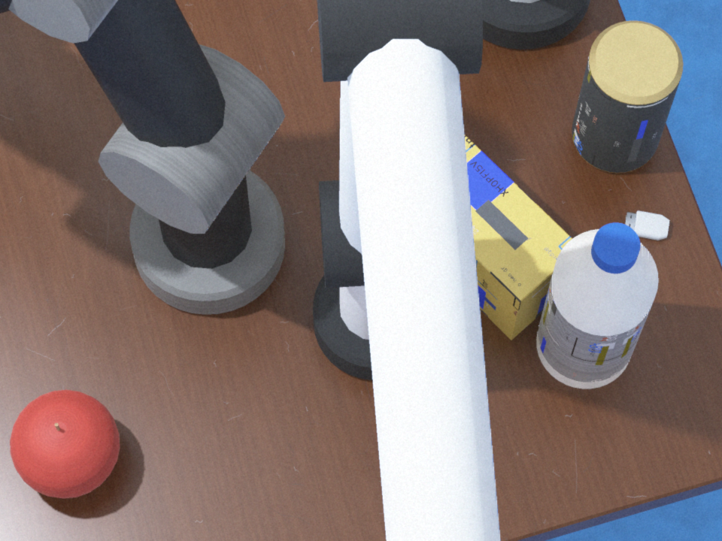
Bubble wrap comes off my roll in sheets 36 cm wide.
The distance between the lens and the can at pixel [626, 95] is 138 cm.
